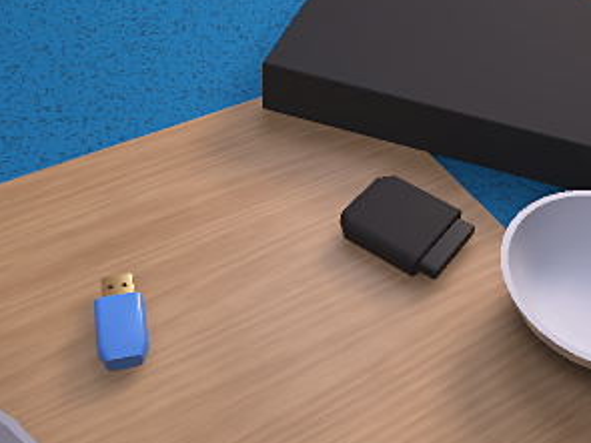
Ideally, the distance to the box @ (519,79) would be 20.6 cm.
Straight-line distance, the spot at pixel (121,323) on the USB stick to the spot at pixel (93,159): 10.5 cm.
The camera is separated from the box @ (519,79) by 40.9 cm.
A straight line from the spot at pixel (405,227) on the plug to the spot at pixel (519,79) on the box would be 10.7 cm long.
